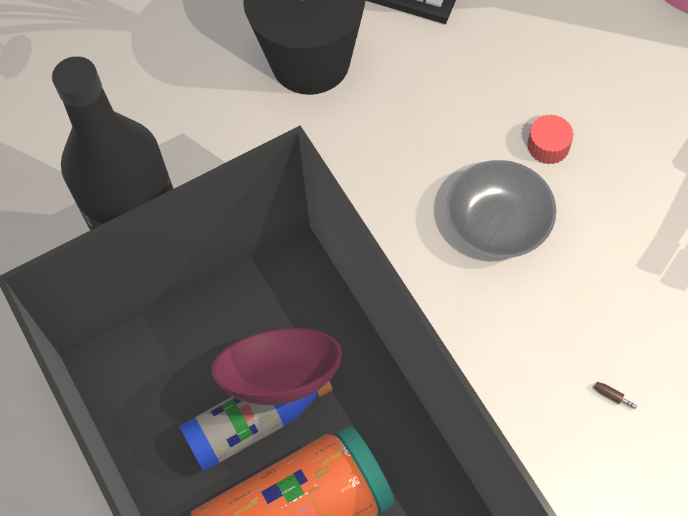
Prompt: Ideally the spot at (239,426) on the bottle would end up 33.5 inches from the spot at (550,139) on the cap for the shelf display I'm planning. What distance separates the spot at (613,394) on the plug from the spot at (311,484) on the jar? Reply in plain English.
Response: That's roughly 11 inches.

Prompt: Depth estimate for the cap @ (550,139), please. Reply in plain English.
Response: Estimated at 42.3 inches.

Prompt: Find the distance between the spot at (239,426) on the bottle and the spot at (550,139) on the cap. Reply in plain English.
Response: Roughly 15.5 inches in a straight line.

